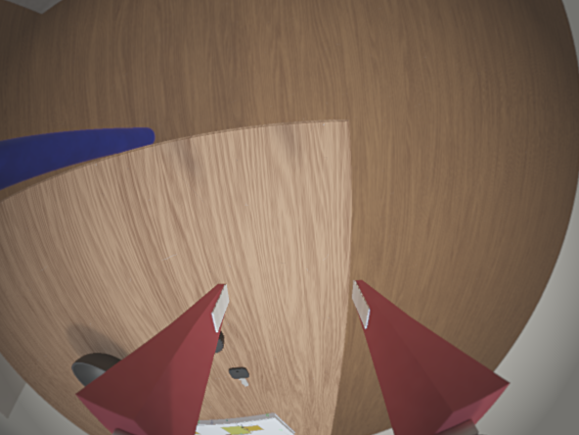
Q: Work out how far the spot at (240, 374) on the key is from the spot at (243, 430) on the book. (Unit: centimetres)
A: ~21.7 cm
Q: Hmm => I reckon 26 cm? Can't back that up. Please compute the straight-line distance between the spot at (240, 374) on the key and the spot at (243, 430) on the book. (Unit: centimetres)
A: ~21.7 cm
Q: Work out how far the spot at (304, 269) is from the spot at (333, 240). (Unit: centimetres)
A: ~3.7 cm
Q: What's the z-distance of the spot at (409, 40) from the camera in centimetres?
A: ~84.9 cm
